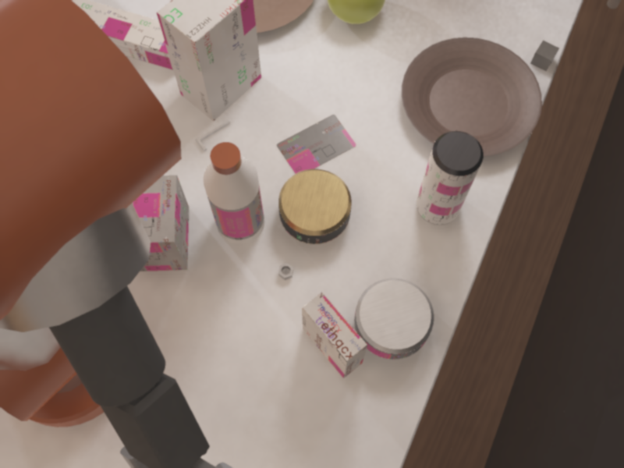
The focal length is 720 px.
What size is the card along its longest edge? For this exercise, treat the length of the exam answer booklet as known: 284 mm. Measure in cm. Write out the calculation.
Distance from the camera ≈ 89.6 cm
Opposite edges: (286, 161), (345, 129)
Apparent size = √((345 − 286)² + (161 − 129)²) = 67 px
Actual size = distance from the camera × apparent size / focal length = 89.6 × 67 / 720 = 8.3 cm
